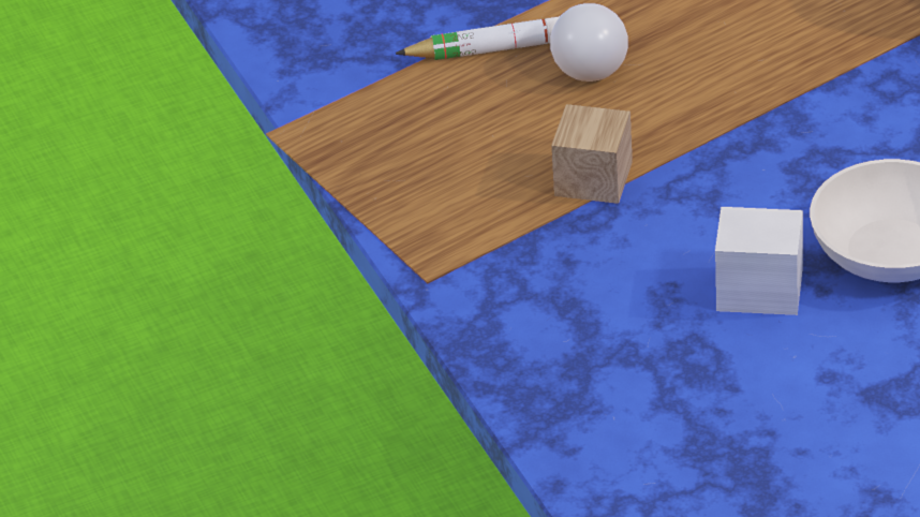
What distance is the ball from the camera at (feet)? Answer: The camera is 8.7 ft from the ball.
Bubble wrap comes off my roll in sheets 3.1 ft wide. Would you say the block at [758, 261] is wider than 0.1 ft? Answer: yes
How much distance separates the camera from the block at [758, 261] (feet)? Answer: 8.1 ft or so.
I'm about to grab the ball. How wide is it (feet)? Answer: Roughly 0.2 ft.
